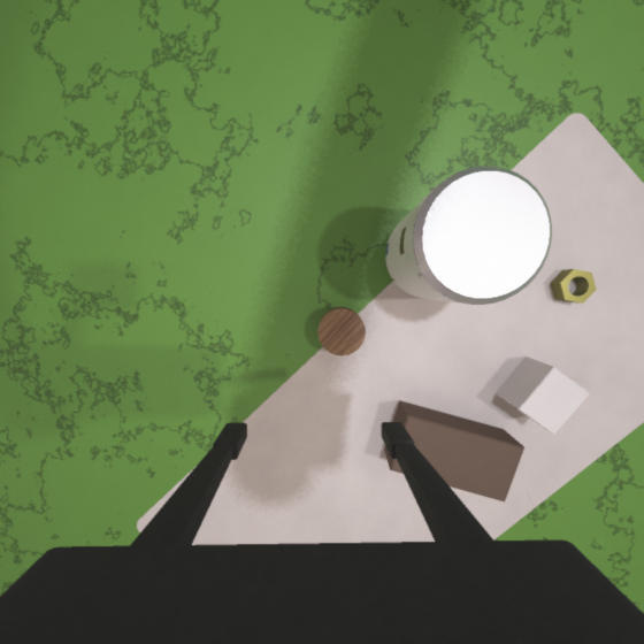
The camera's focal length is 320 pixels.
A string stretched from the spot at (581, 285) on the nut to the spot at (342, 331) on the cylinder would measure 206mm.
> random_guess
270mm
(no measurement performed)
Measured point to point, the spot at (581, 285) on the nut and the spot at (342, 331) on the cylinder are 206mm apart.
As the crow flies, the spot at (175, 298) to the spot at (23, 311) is 146mm.
